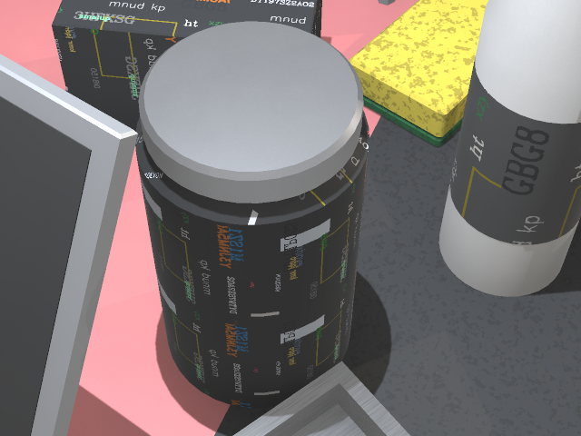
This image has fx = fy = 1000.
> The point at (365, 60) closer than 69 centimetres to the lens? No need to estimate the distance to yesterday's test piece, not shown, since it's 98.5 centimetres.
Yes.
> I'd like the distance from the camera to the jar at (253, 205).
32.2 centimetres.
